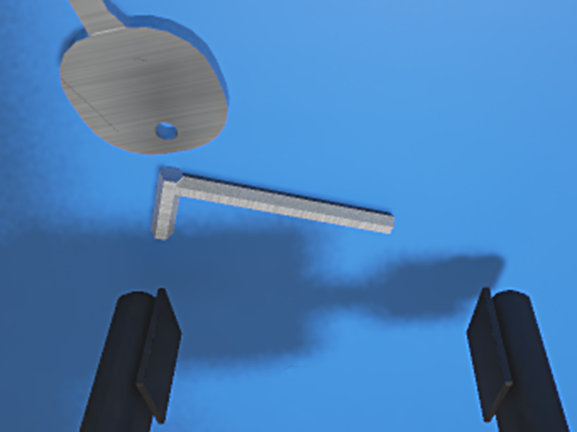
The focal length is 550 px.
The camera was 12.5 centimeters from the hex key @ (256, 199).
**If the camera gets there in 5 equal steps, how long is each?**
2.5 centimeters

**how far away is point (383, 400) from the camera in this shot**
22.9 centimeters

